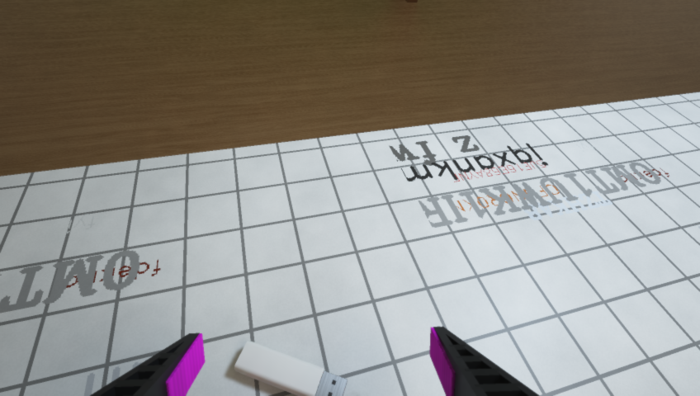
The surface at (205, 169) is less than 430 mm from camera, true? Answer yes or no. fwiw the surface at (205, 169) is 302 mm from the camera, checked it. yes
